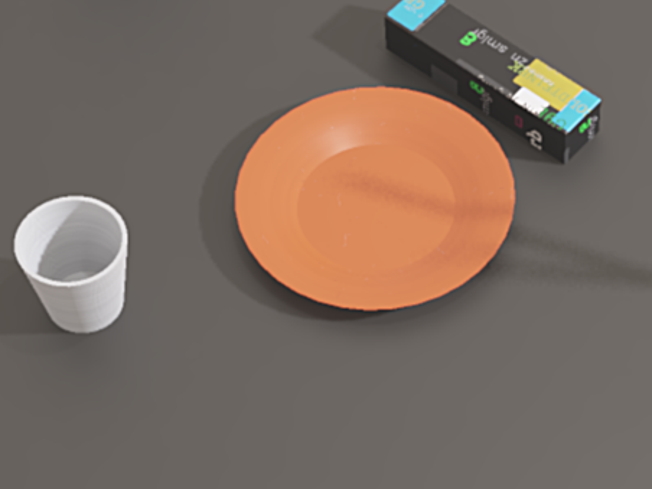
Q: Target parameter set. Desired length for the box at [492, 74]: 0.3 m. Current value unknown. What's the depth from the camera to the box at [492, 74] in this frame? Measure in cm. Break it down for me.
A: Real size ≈ 19.3 cm
Edges: (392, 9), (591, 137)
Size in the image = √((591 − 392)² + (137 − 9)²) = 237 px
Focal length ≈ 2520 px
Distance = focal length × real size ÷ size in the image = 2520 × 19.3 ÷ 237 = 205.2 cm
